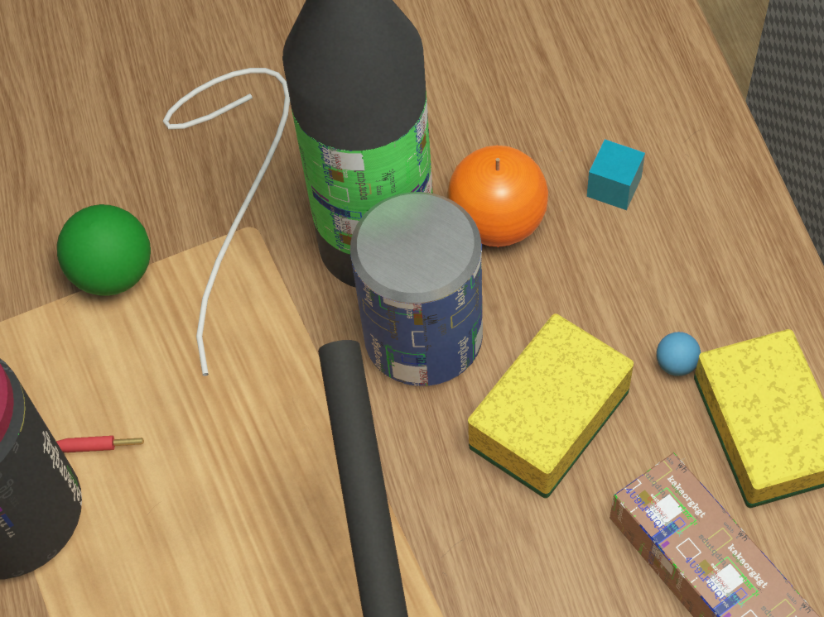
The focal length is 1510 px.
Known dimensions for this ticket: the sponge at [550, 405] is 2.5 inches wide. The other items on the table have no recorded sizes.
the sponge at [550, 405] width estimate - 2.5 inches.
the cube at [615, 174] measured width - 1.2 inches.
